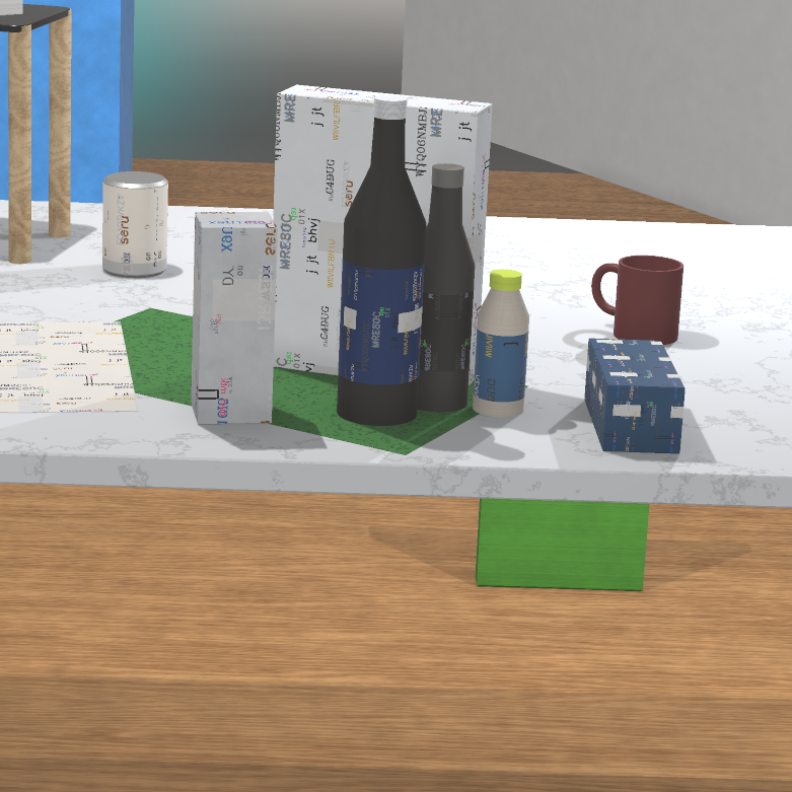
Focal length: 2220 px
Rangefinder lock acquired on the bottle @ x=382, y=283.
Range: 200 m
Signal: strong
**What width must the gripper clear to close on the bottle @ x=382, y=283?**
~7 cm

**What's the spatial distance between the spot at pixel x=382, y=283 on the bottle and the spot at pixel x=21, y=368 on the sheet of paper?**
~40 cm

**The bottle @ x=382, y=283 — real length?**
~31 cm

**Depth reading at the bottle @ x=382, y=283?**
200 m can't be right. It looks like about 202 cm.

